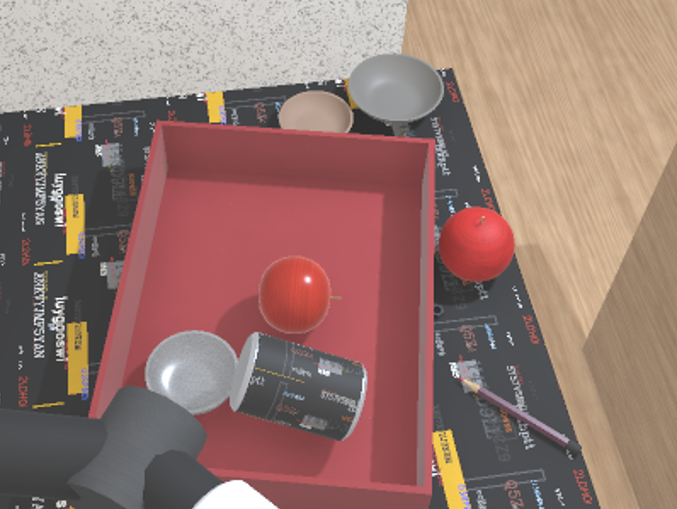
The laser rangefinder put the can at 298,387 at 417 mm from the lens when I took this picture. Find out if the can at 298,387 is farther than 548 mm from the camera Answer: no
